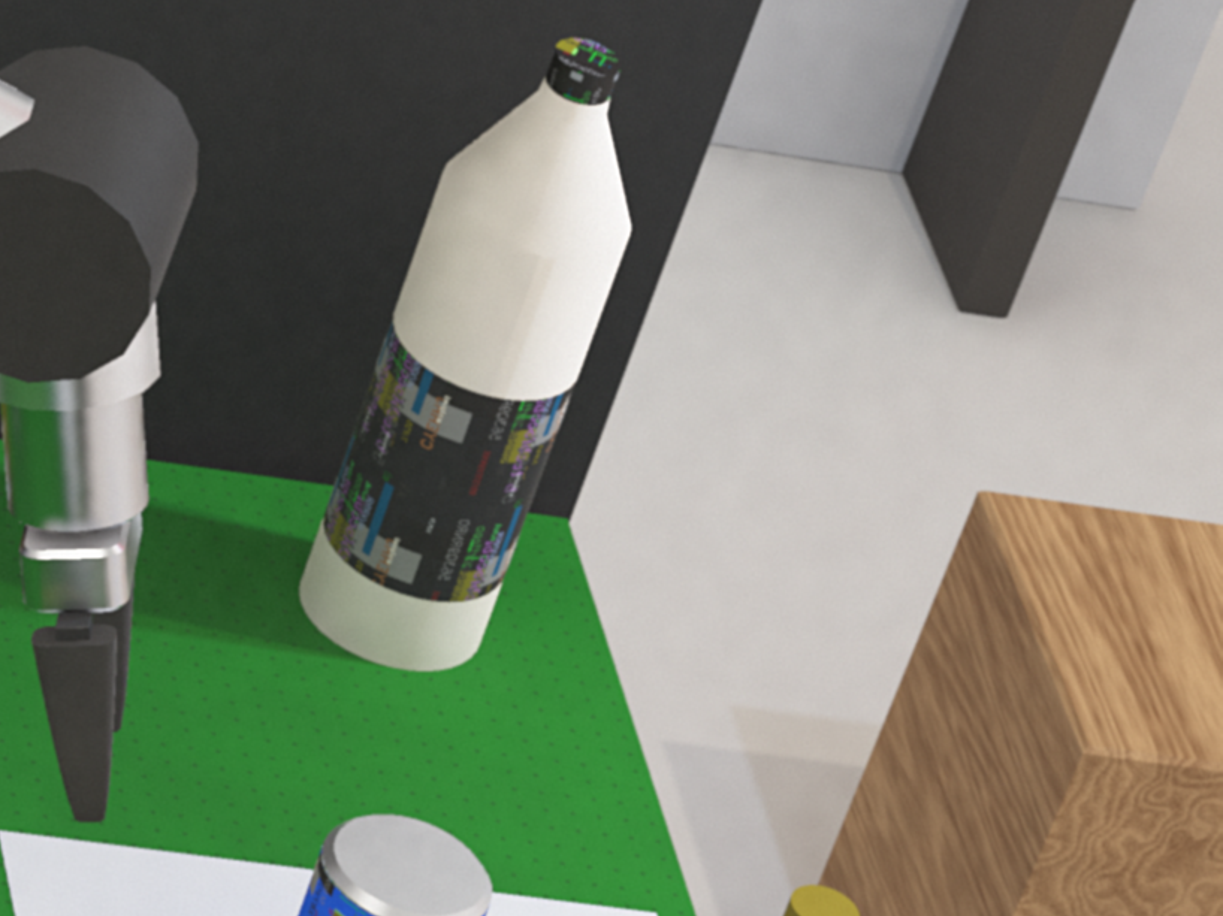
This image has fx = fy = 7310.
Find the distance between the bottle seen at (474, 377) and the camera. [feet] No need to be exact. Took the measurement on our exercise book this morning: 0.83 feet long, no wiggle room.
Somewhere near 11 feet.

